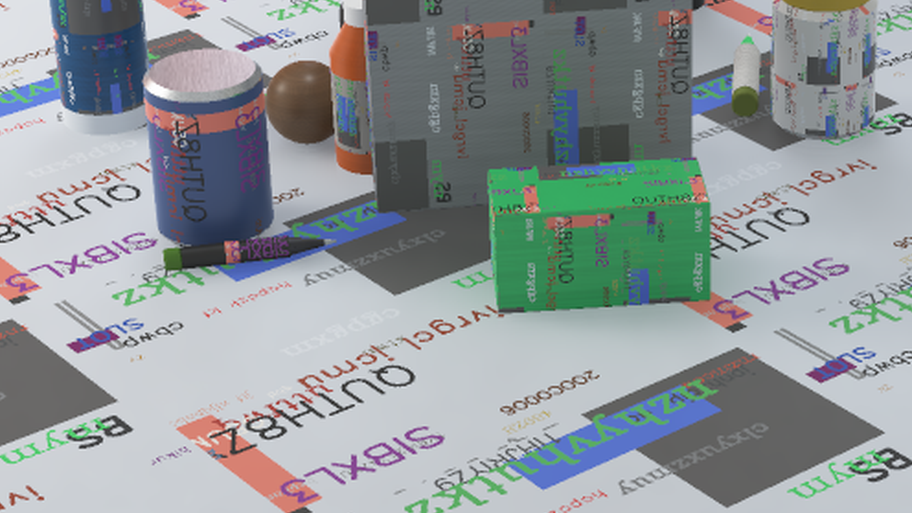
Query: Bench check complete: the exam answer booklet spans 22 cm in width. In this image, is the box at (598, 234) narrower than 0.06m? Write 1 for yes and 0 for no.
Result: 0
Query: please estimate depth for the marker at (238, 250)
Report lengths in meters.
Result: about 1.76m
